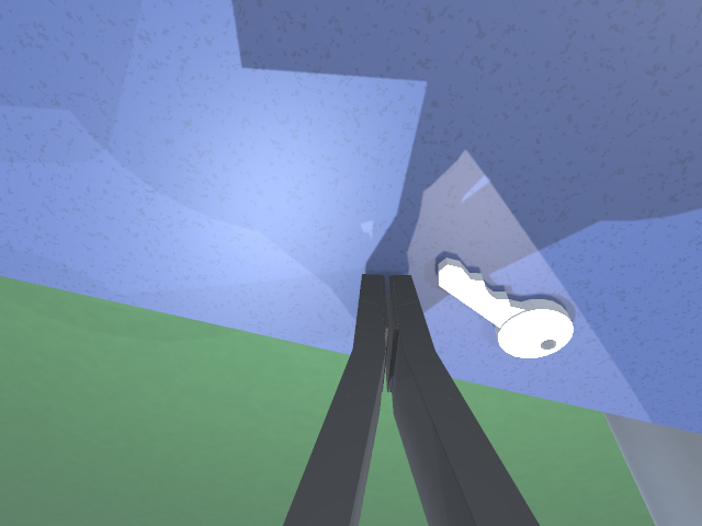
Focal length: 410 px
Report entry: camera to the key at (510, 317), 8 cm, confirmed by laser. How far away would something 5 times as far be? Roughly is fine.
40 cm
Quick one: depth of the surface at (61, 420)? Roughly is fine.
151 cm
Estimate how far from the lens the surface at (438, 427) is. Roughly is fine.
5 cm
